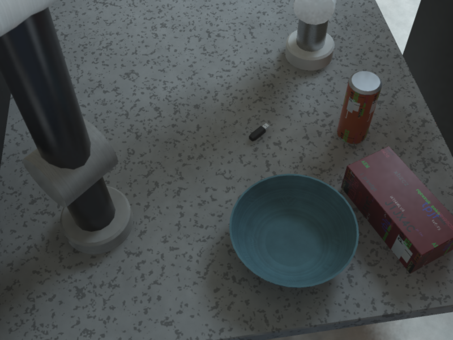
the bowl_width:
19 cm
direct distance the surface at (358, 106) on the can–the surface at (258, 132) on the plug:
18 cm
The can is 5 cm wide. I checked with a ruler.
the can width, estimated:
5 cm
